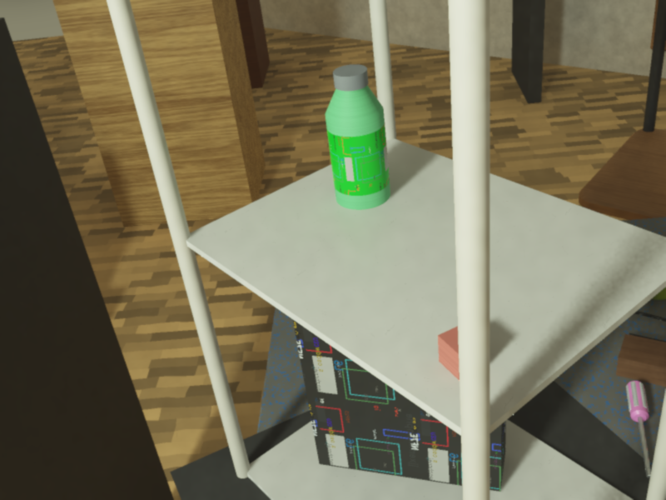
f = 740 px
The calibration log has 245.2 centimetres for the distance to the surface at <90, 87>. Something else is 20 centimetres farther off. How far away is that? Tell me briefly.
It works out to 265.2 centimetres.

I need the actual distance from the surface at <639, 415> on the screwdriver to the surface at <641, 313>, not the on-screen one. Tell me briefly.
20.6 centimetres

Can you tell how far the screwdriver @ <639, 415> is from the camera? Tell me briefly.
The depth is 85.4 centimetres.

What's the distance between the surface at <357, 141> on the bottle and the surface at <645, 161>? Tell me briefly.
Straight line: 133.5 centimetres.

